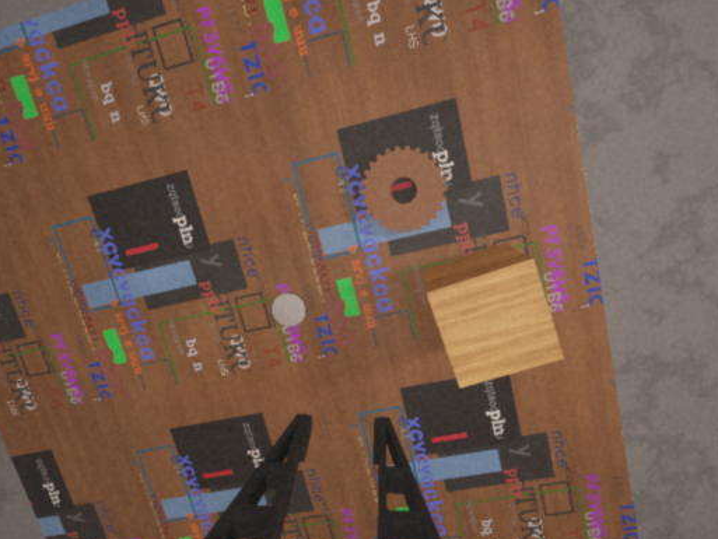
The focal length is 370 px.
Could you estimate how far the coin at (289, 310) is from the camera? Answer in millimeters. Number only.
224

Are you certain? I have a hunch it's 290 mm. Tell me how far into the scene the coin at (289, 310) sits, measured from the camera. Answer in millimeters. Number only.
224

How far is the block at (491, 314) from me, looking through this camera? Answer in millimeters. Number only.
162

